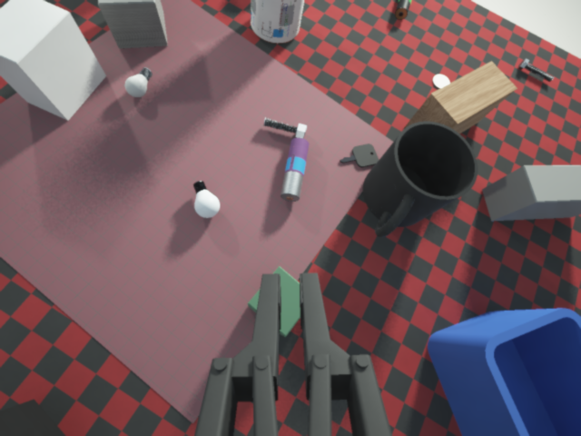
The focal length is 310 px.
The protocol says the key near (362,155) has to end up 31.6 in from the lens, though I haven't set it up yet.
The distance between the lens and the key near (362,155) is 14.5 in.
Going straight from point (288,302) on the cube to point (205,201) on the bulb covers 5 in.
